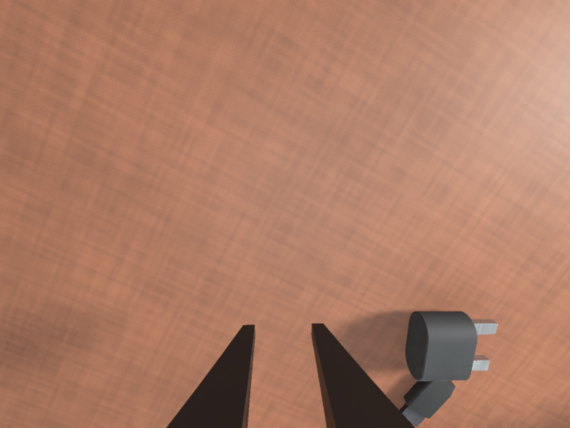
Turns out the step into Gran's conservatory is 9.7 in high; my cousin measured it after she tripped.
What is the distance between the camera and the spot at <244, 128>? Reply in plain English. Its depth is about 5.2 in.
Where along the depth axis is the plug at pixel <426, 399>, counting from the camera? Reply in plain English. Looks like 6.4 in.
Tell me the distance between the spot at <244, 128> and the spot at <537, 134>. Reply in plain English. Approximately 5.5 in.
